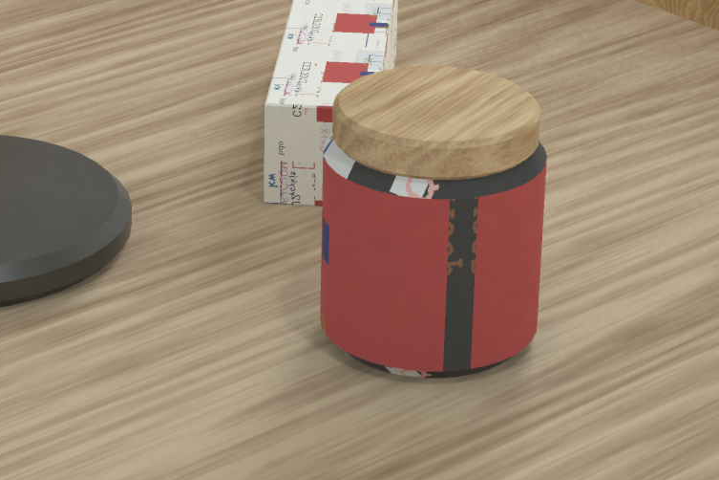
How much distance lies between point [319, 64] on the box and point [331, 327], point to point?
around 18.2 cm
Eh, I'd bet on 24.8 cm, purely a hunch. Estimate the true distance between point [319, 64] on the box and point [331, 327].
around 18.2 cm
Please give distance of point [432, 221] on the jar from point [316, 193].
around 17.1 cm
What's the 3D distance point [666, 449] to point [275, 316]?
around 17 cm
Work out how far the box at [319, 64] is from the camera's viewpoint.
around 111.6 cm
